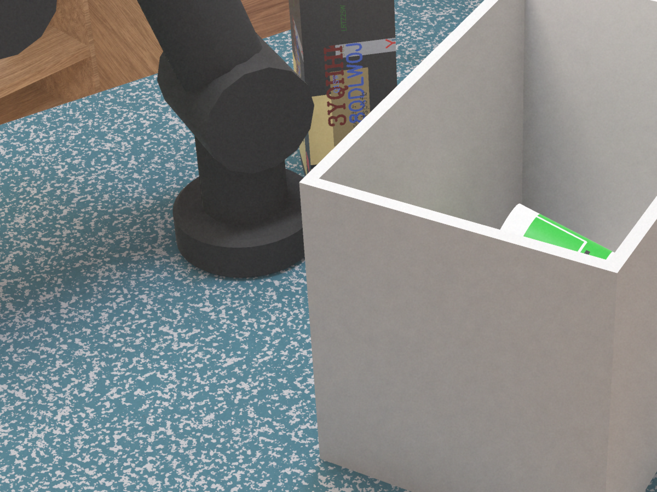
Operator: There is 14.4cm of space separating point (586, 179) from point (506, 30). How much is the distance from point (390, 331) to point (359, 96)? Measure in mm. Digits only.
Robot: 332
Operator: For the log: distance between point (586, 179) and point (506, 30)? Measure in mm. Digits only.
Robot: 144
